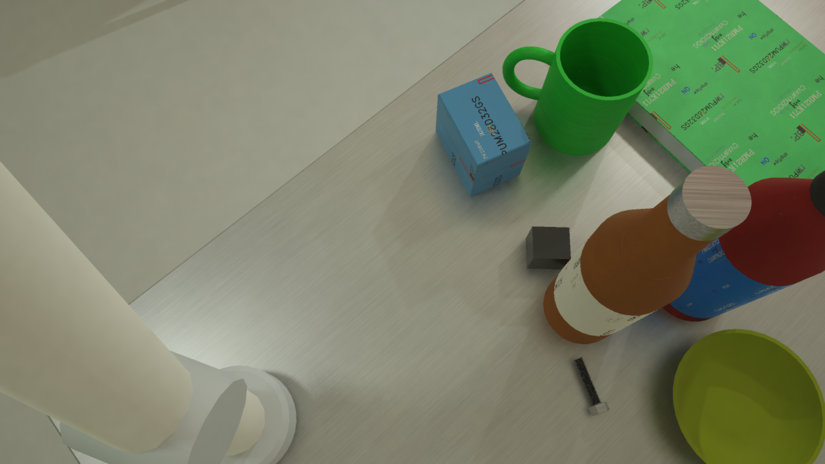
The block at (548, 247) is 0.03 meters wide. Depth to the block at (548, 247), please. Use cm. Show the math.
Physical span = 3.0 cm (from the question)
Endpoints: (526, 247), (570, 247)
Apparent span = 570 - 526 = 44 px
Focal length ≈ 610 px
Depth = focal length × physical span / apparent span = 610 × 3.0 / 44 = 41.6 cm
